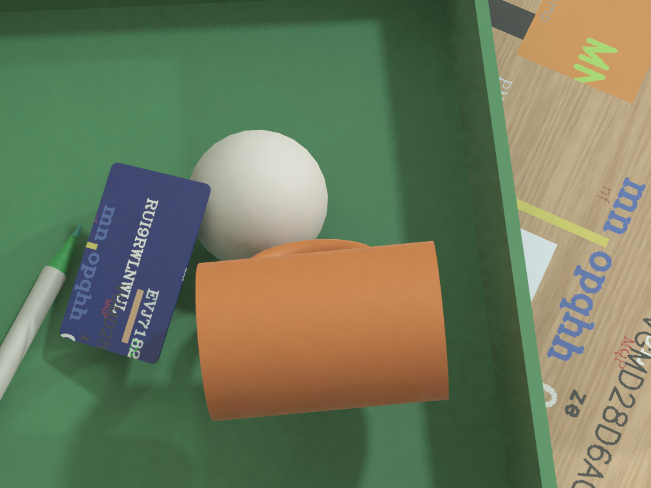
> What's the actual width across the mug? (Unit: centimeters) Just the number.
10
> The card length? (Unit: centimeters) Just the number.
8.6
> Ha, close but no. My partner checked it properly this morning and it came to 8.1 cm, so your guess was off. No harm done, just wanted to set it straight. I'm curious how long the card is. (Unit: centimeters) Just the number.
8.1
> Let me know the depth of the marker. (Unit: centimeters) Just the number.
71.1
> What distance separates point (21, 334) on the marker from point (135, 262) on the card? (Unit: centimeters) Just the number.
6.2
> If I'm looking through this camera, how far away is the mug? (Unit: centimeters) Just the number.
61.3
